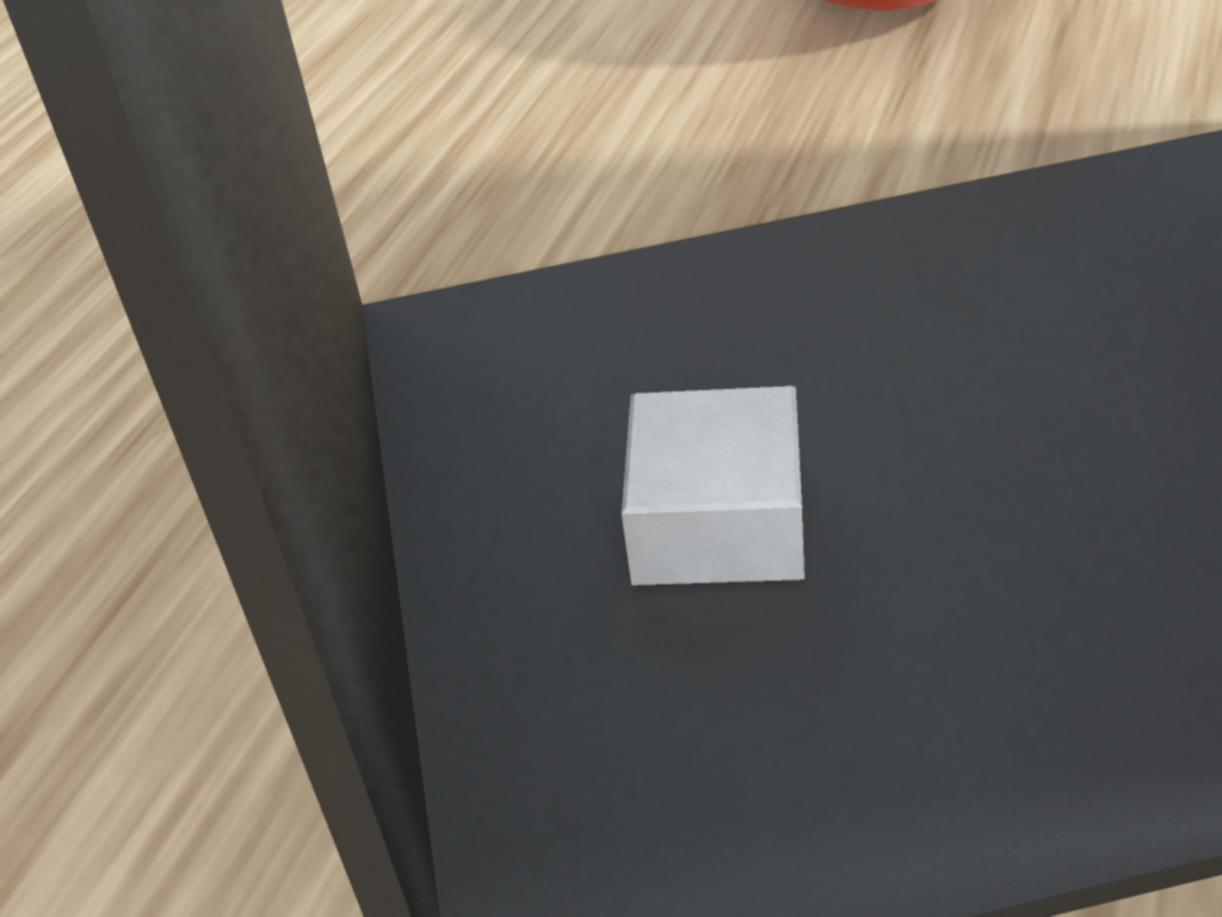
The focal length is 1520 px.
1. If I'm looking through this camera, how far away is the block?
9.5in.
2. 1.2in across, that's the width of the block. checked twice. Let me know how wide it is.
1.2in.
